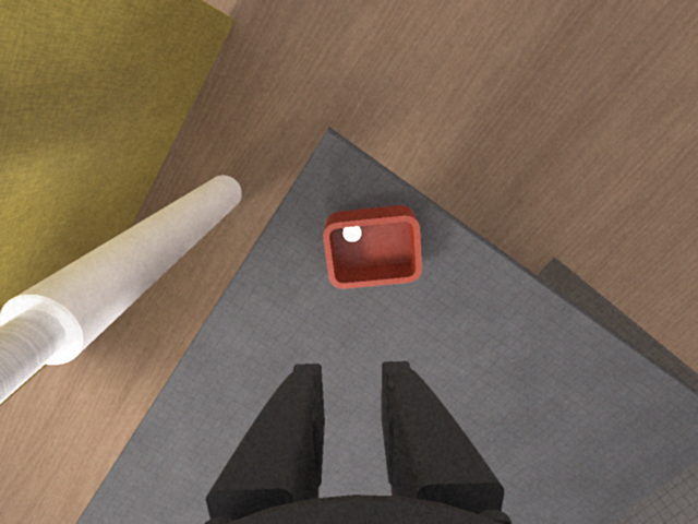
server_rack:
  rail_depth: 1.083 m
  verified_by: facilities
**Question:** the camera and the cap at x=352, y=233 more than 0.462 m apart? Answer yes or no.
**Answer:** No.

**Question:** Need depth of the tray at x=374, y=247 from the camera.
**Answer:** The depth is 0.429 m.

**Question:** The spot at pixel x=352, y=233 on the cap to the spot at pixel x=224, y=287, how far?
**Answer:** ~0.895 m

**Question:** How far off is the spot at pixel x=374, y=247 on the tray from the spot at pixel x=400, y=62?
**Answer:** roughly 0.718 m

